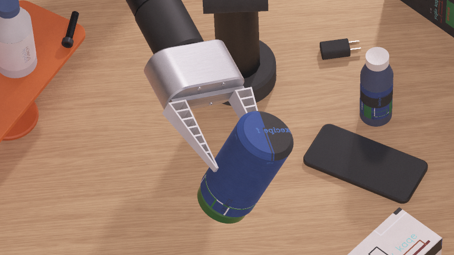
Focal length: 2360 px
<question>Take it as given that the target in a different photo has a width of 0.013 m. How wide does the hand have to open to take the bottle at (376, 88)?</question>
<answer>roughly 0.04 m</answer>
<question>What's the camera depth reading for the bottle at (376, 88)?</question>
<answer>It's about 3.03 m away.</answer>
